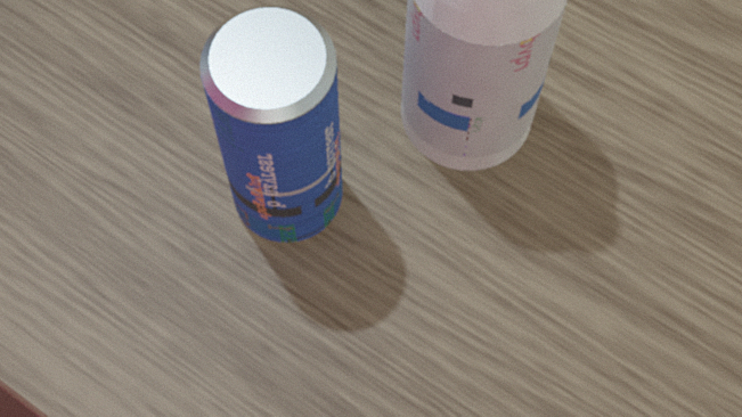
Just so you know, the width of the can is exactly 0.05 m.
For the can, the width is 0.05 m.
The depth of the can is 0.43 m.
